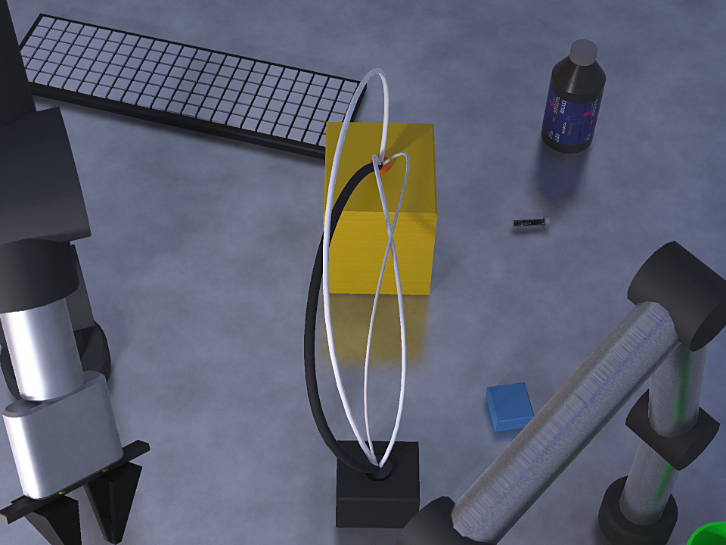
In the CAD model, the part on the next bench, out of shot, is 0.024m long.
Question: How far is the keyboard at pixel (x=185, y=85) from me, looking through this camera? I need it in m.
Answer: Roughly 1.636m.

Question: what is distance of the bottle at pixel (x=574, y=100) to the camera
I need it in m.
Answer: Estimated at 1.534m.

